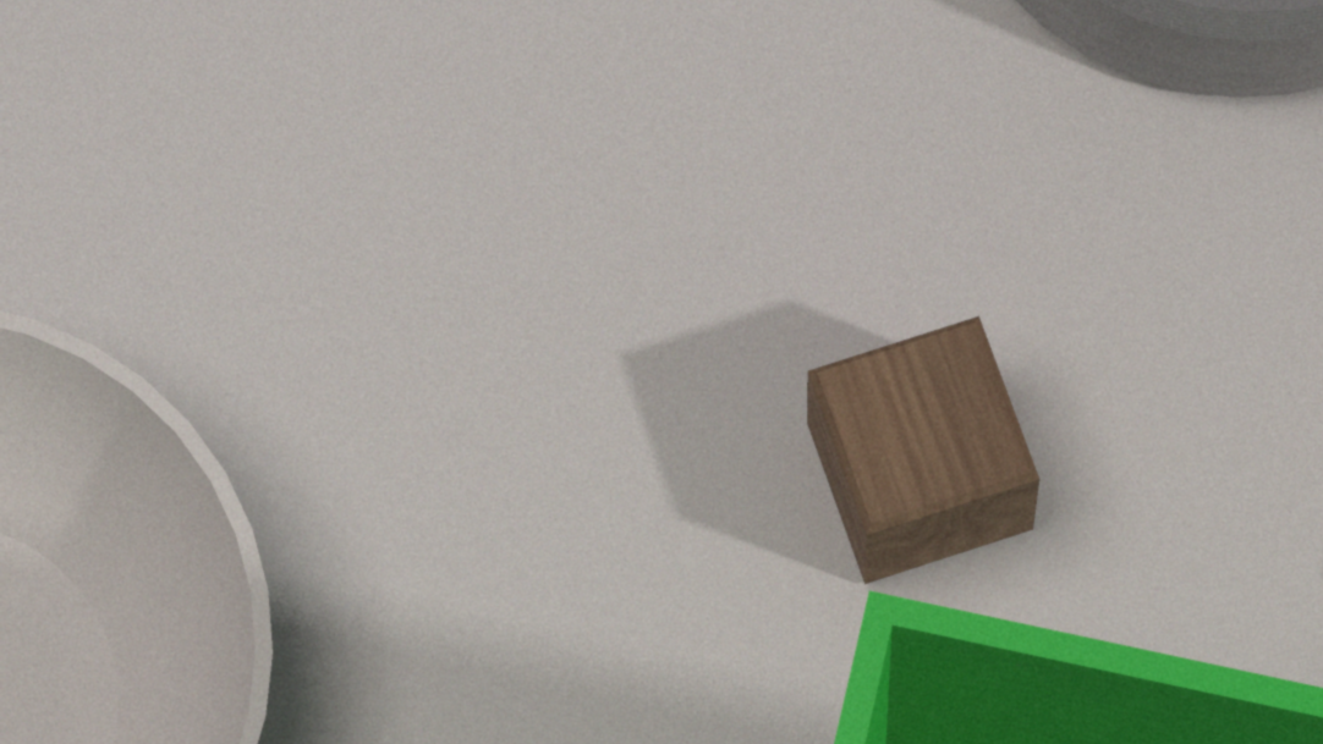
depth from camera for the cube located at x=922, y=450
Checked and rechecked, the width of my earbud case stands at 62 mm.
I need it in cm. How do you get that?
True span ≈ 3.6 cm
Opposite edges: (828, 480), (1016, 417)
Span in pixels = √((1016 - 828)² + (480 - 417)²) = 198 px
Focal length ≈ 5530 px
Depth = focal length · true span / span in pixels = 5530 · 3.6 / 198 = 100.5 cm
